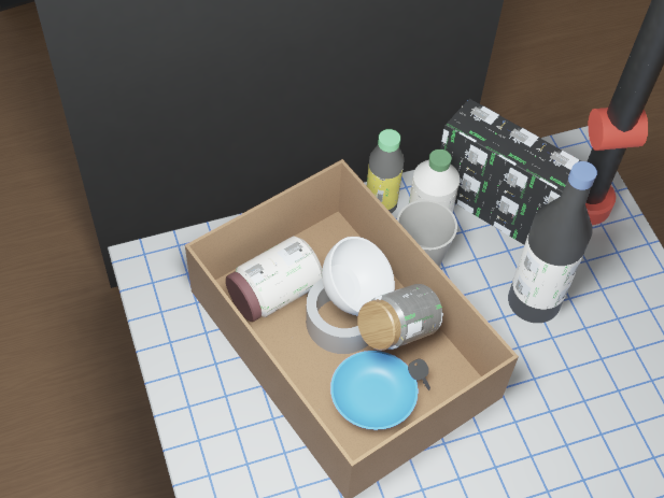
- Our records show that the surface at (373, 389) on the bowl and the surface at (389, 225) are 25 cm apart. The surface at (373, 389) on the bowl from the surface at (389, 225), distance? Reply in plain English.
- A straight line from the surface at (373, 389) on the bowl to the surface at (389, 225) would be 25 cm long.
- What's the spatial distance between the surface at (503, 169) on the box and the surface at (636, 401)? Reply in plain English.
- Going straight from the surface at (503, 169) on the box to the surface at (636, 401) covers 40 cm.
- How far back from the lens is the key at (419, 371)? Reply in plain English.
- Seen from the camera, the key at (419, 371) lies at a depth of 157 cm.
